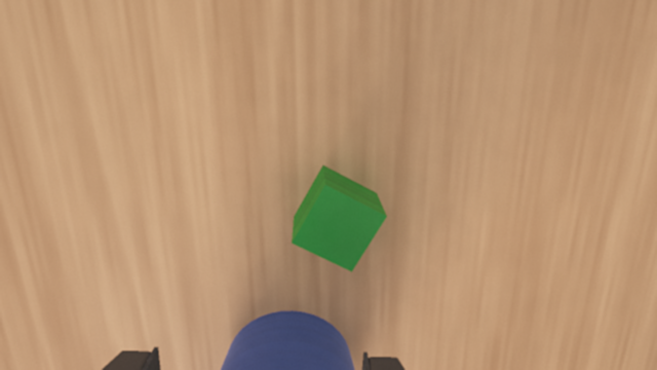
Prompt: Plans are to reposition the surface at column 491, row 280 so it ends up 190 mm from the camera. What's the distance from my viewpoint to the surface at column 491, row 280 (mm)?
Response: about 174 mm

